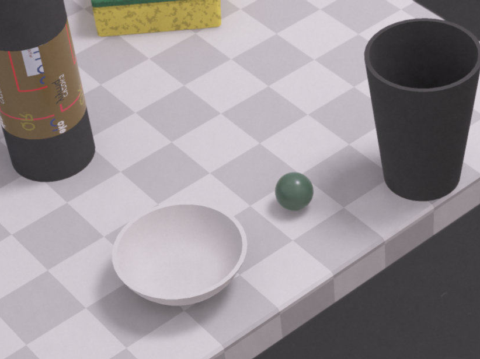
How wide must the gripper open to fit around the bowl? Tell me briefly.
Close to 8.5 centimeters.
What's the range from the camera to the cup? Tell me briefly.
Around 84.9 centimeters.
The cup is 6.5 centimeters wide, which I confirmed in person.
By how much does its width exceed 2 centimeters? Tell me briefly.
Going by the figure you gave, it's 4.5 centimeters.
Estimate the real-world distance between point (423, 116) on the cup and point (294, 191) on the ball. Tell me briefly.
It comes to 10.4 centimeters.
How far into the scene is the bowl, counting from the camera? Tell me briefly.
88.9 centimeters.
